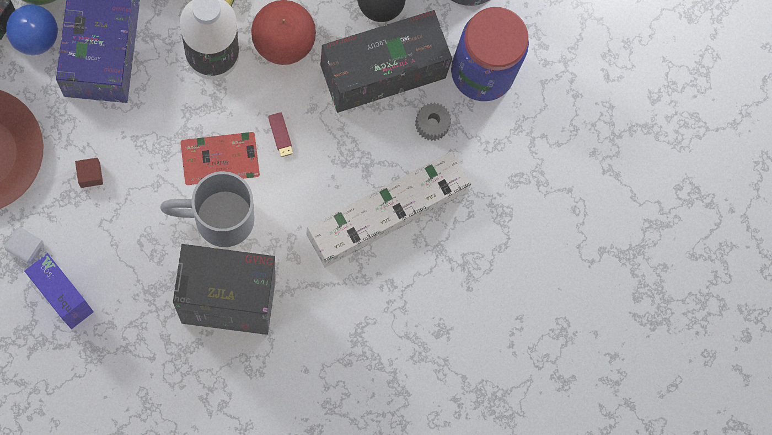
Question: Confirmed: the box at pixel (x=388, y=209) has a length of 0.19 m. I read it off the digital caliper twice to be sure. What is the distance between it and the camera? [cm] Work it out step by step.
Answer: Real size ≈ 19.0 cm (as stated)
Opposite edges: (314, 248), (462, 169)
Size in the image = sqrt((462 - 314)^2 + (248 - 169)^2) = 168 px
Focal length ≈ 1590 px
Distance = focal length * real size / size in the image = 1590 * 19.0 / 168 = 179.8 cm
